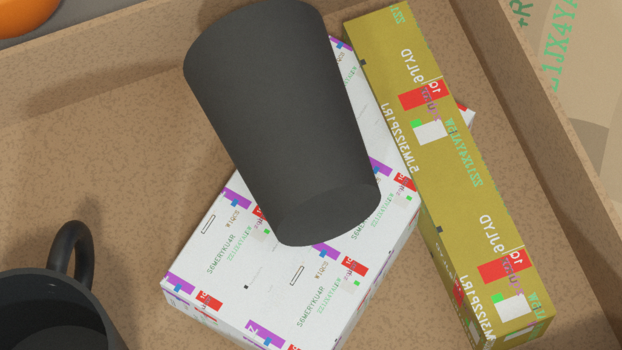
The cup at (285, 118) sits 574 millimetres from the camera.
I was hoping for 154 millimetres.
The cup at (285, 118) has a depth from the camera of 574 millimetres.
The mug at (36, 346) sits 624 millimetres from the camera.
